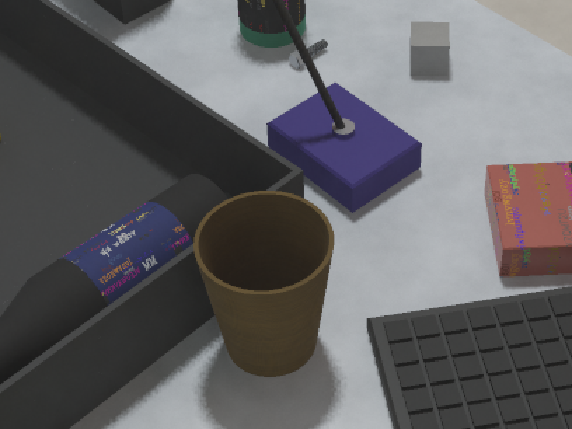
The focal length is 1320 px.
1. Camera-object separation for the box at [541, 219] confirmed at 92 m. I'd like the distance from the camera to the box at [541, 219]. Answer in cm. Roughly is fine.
I think there's been a mix-up: it looks like 92 centimetres, not 92 m.
